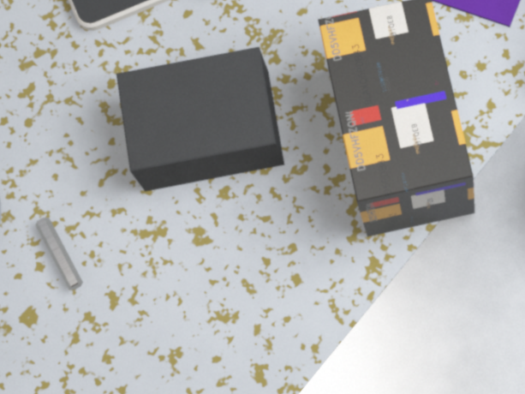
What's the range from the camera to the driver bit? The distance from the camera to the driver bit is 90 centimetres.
90 centimetres
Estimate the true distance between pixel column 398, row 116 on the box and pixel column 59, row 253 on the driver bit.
22.7 centimetres
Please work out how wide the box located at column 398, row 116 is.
6.7 centimetres
